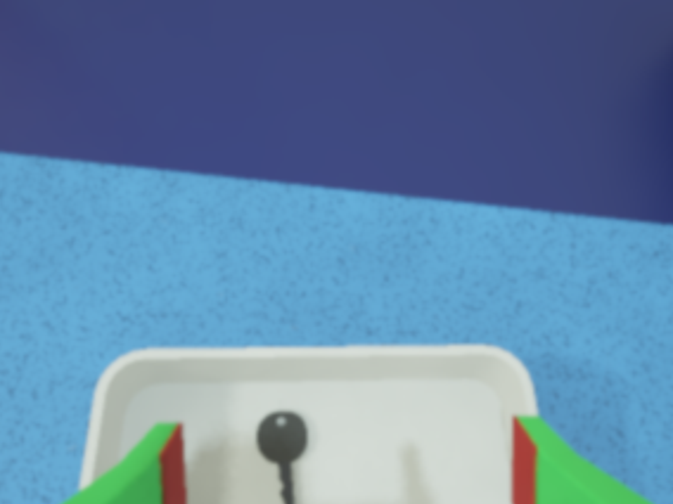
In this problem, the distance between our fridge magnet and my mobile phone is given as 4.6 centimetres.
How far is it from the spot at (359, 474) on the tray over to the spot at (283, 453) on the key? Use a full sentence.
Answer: The straight-line distance between the spot at (359, 474) on the tray and the spot at (283, 453) on the key is 3.4 centimetres.
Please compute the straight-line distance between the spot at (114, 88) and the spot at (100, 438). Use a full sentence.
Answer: The vector from the spot at (114, 88) to the spot at (100, 438) has a length of 145 centimetres.
